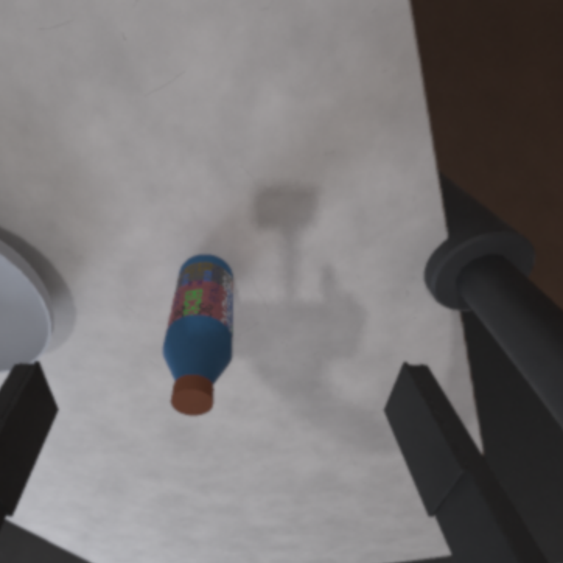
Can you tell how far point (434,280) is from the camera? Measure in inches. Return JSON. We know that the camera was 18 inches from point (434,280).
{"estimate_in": 18}

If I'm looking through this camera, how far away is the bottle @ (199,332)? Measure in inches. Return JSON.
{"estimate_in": 12.7}

